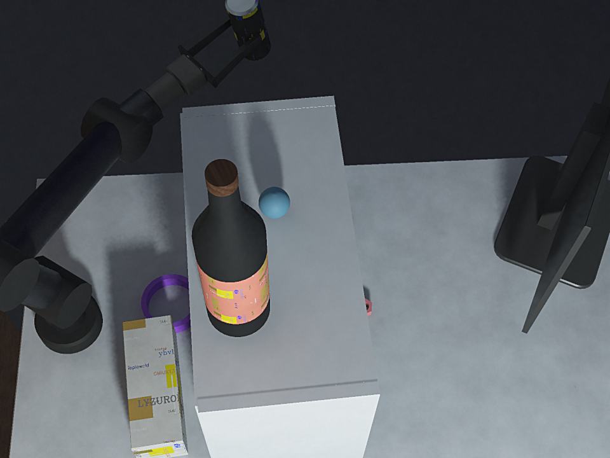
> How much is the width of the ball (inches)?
1.5
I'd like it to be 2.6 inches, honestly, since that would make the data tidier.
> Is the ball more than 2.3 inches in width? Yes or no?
no
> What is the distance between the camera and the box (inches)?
49.7
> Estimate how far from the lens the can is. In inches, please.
54.8
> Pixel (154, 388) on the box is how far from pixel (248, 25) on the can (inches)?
22.8
